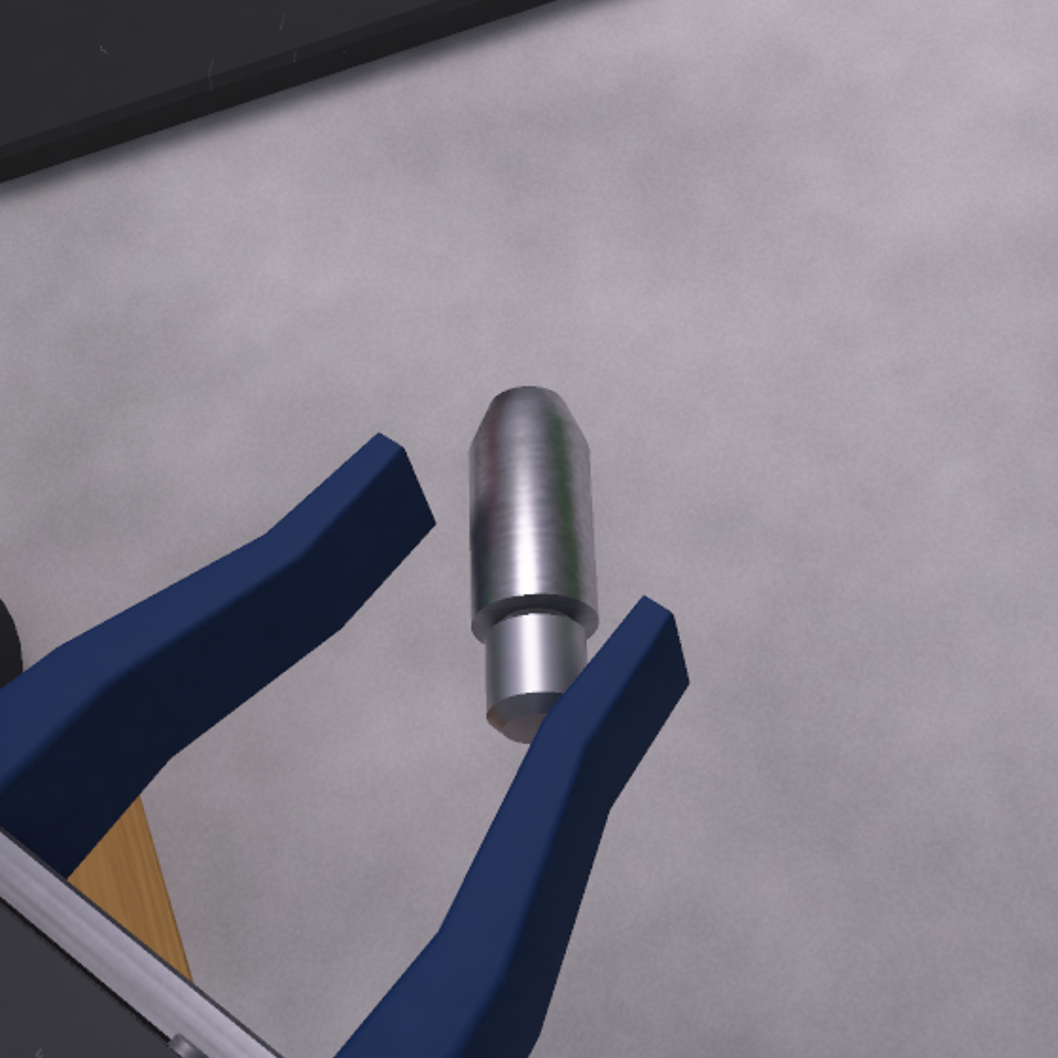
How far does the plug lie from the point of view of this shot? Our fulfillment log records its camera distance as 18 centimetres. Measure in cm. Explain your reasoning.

Distance ≈ 18.0 cm (as stated)
No estimate is needed, so the answer is 18.0 cm.
